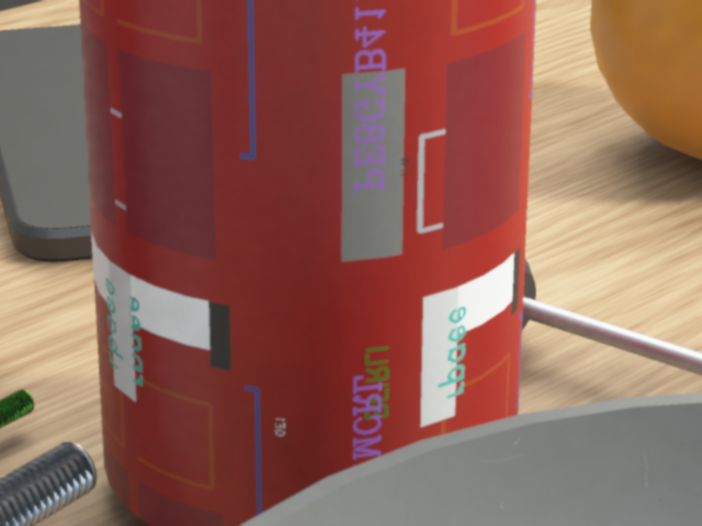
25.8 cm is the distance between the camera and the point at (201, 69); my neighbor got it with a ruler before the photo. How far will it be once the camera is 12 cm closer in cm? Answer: 13.8 cm.
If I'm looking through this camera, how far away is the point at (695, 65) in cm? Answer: ~41.1 cm.
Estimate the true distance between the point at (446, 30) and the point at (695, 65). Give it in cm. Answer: ~16.3 cm.
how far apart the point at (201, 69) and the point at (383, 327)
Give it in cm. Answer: ~4.4 cm.
